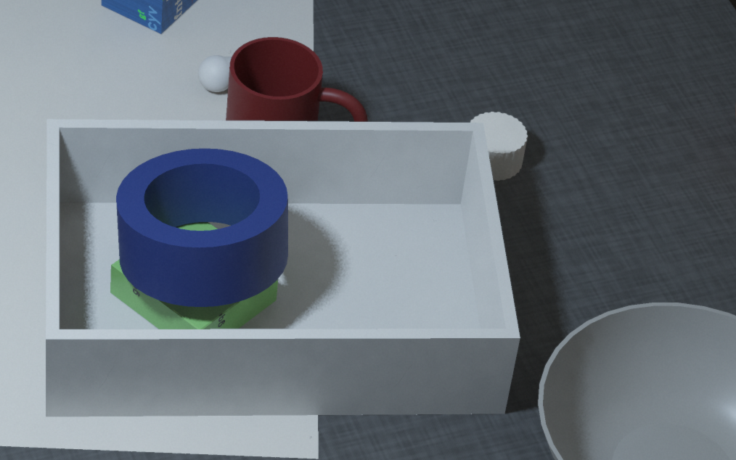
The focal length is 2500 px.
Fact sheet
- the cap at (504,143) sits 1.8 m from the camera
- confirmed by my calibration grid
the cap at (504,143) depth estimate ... 1.8 m.
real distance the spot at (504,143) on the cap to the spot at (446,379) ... 0.24 m.
